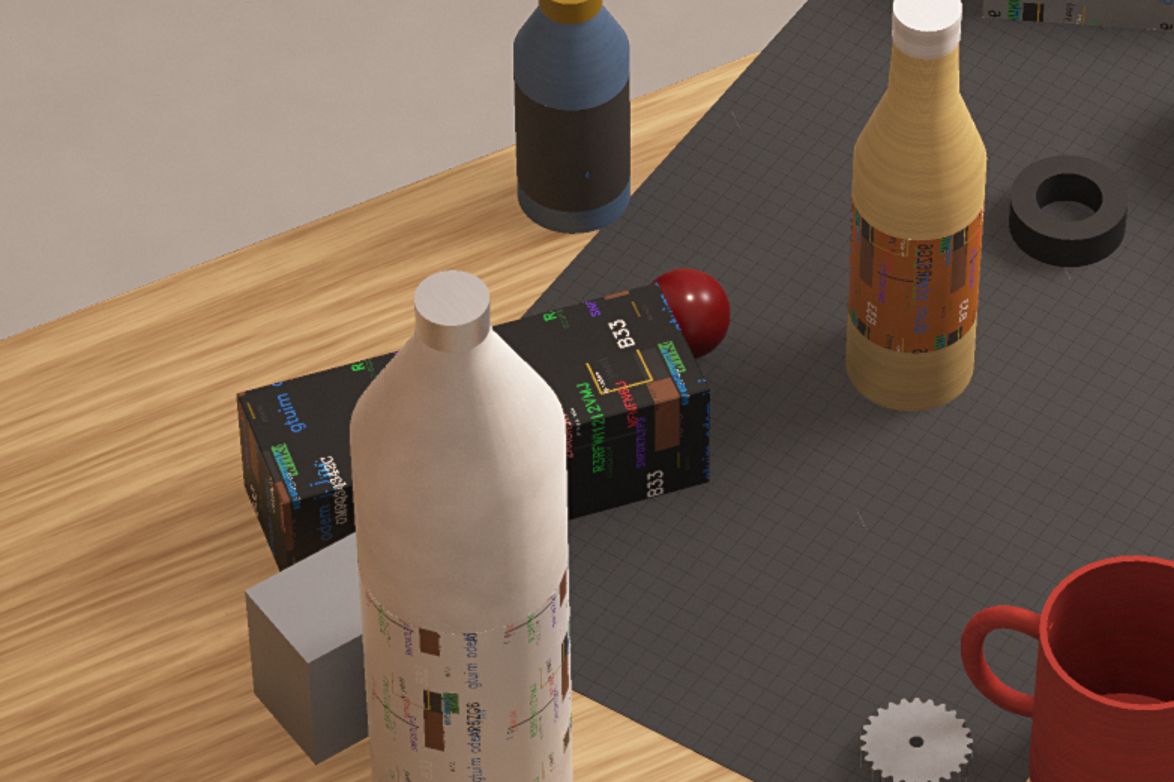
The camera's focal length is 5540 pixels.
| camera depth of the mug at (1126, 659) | 2.44 m |
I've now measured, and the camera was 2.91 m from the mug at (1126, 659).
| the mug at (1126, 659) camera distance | 2.91 m |
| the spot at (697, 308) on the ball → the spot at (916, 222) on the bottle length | 0.16 m |
